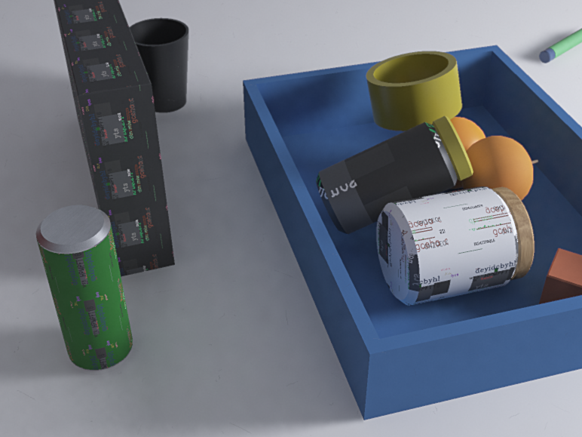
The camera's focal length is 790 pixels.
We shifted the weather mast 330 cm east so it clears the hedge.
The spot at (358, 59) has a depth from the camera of 104.6 cm.
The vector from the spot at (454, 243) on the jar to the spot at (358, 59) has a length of 46.9 cm.
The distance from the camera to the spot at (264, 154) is 80.2 cm.
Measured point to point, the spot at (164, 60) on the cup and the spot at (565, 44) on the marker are 52.7 cm apart.
